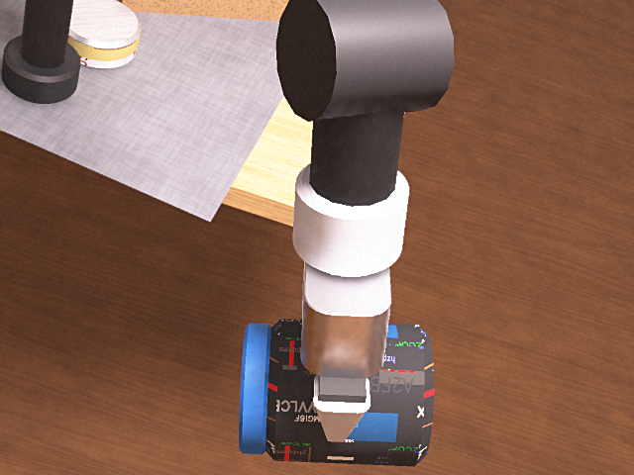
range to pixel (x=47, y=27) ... 1014 mm.
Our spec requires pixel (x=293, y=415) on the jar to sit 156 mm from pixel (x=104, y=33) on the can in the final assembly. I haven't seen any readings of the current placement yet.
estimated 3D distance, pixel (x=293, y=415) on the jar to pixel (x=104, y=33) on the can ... 636 mm.
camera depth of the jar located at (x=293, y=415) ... 589 mm.
